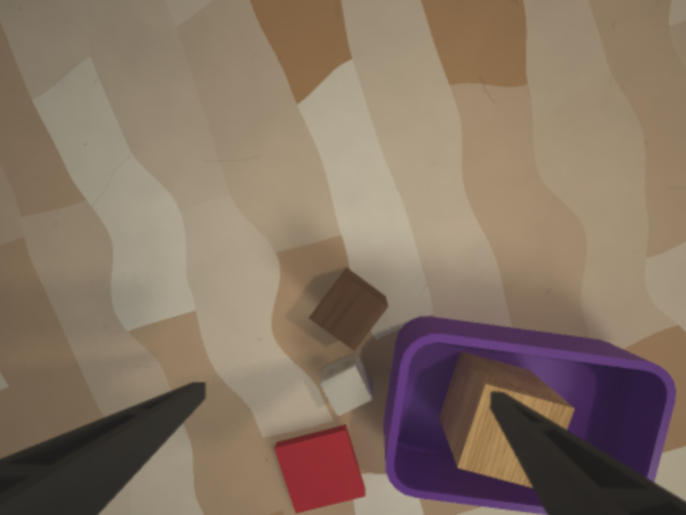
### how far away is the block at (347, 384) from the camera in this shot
approximately 189 mm

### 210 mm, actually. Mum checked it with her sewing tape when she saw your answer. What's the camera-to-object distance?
210 mm

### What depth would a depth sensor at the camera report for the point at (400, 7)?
approximately 217 mm

